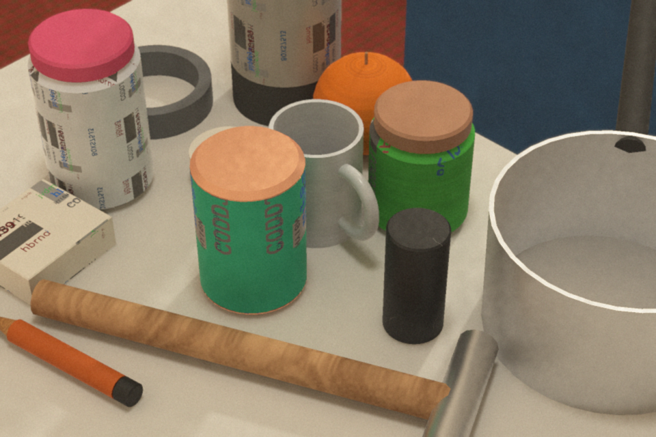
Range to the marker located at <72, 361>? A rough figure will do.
0.83 metres
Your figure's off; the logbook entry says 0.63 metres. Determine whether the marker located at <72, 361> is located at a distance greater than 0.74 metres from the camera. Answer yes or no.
no
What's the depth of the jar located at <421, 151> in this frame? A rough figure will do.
0.67 metres
